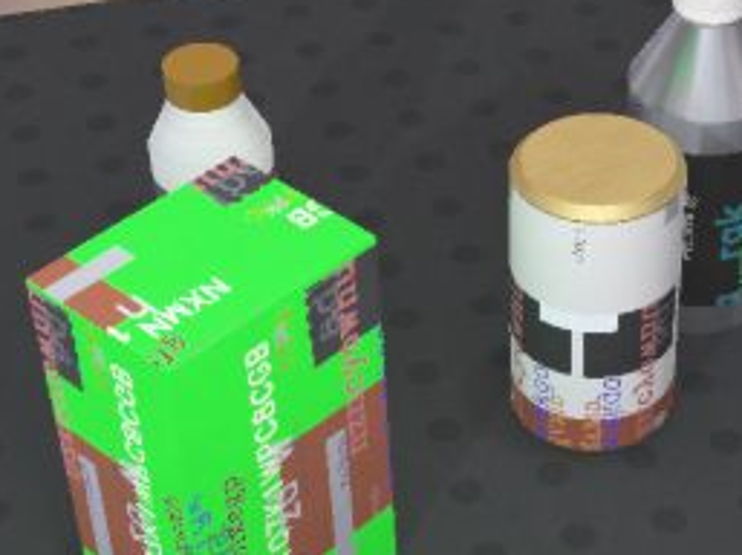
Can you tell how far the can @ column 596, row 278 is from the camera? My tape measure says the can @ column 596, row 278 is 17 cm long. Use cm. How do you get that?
Actual size = 17.0 cm (your figure)
Endpoints: (597, 114), (597, 449)
Size in the image = 449 − 114 = 335 px
Focal length ≈ 2090 px
Distance from the camera = focal length × actual size ÷ size in the image = 2090 × 17.0 ÷ 335 = 106.1 cm
